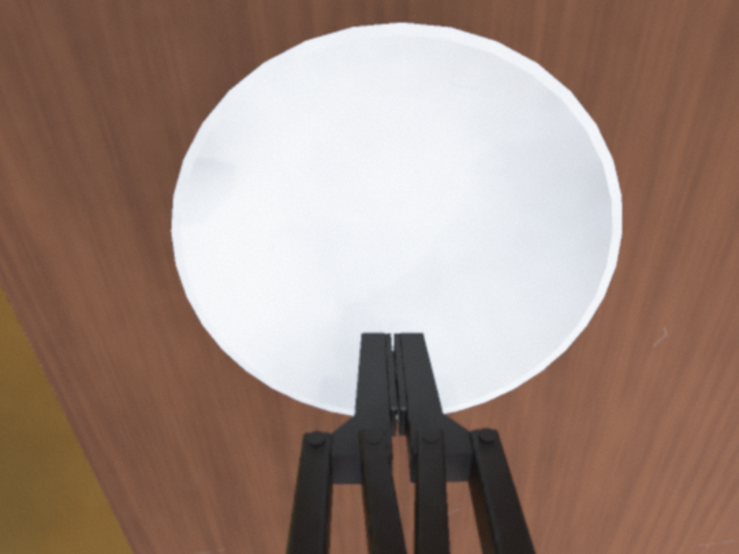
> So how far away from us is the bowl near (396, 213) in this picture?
I'd say 206 mm.
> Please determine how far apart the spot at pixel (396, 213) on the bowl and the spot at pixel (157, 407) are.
It comes to 164 mm.
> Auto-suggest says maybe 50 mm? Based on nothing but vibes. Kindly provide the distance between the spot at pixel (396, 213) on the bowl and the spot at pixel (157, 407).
I get 164 mm.
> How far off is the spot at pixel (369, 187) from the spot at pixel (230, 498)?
About 216 mm, straight-line.
